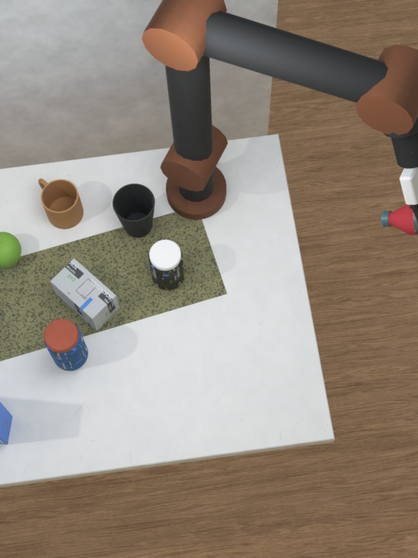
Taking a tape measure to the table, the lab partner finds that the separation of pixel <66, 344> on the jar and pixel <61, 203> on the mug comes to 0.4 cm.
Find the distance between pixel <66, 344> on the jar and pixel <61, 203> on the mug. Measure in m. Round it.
That 0.4 cm doesn't fit this picture. I'd estimate 0.4 m.

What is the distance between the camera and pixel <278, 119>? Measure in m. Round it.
Somewhere near 3.2 m.

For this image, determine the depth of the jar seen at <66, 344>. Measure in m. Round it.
Close to 1.9 m.

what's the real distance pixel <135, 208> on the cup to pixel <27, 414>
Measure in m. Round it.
approx 0.5 m

